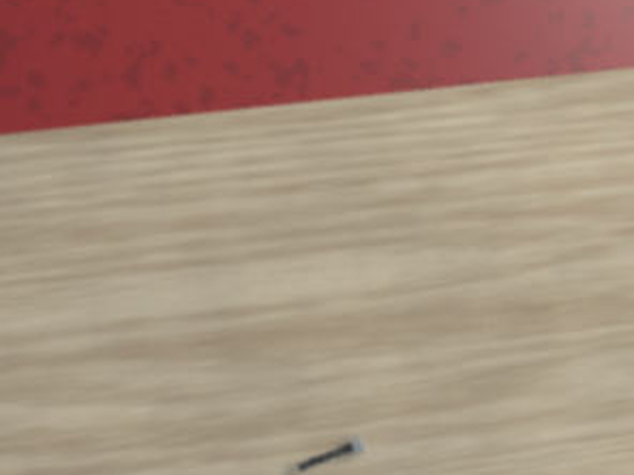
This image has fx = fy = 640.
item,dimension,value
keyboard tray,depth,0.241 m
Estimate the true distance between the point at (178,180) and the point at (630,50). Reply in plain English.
About 0.138 m, straight-line.

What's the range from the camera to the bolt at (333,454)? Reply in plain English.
0.176 m, roughly.

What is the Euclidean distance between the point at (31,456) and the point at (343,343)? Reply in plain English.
I'd say 0.091 m.

